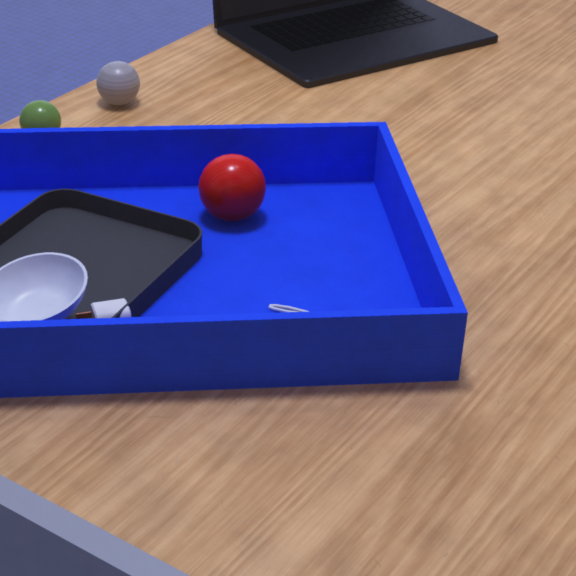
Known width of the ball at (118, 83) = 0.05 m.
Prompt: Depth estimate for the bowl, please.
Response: 1.12 m

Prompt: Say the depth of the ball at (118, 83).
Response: 1.49 m

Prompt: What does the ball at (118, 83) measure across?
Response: 0.05 m

